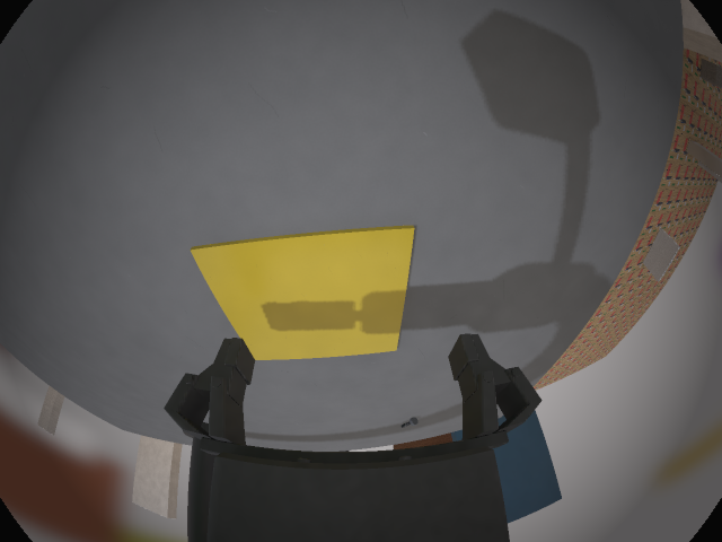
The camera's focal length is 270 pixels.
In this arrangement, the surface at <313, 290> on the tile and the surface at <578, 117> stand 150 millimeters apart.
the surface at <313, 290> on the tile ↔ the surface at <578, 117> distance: 150 millimeters
